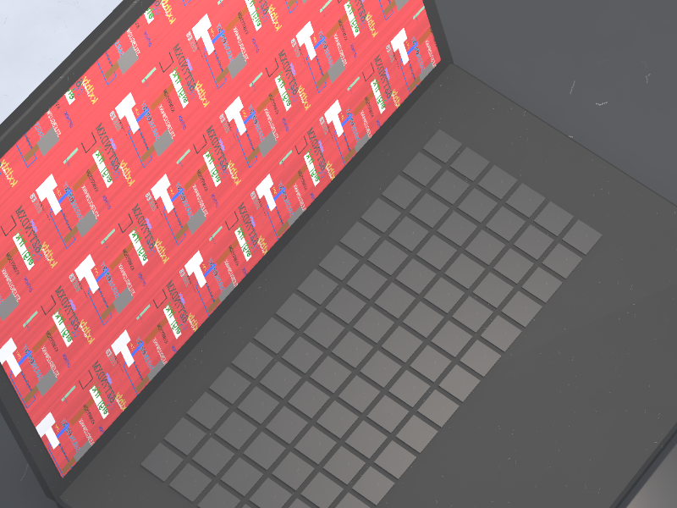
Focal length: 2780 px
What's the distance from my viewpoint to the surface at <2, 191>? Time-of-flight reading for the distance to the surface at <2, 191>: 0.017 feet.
0.017 feet can't be right. It looks like about 4.3 feet.

